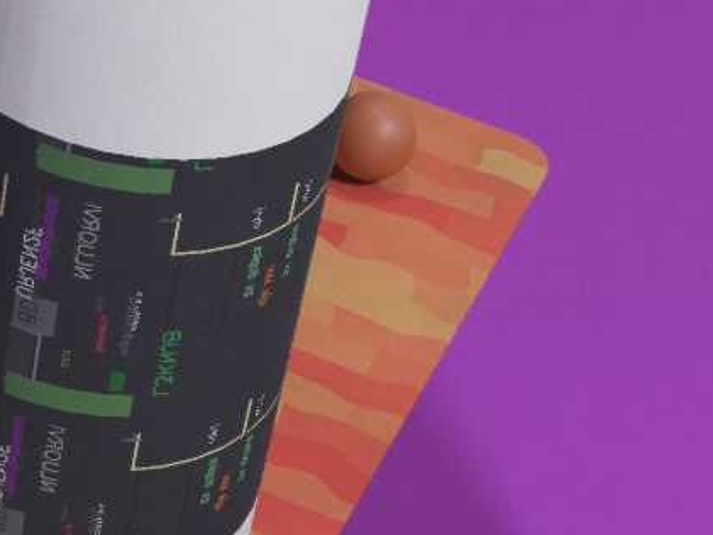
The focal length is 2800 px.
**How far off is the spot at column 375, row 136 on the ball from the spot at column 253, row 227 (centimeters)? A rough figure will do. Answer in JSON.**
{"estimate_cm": 24}

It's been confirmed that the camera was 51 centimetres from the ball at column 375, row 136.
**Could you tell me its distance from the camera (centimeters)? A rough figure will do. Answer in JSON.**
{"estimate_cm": 51}

